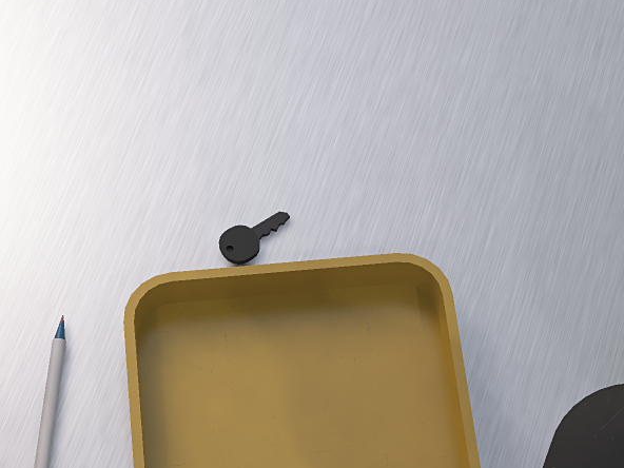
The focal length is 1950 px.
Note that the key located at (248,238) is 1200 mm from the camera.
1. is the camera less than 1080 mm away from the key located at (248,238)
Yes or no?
no
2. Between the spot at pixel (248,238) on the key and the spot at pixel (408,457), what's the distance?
about 172 mm
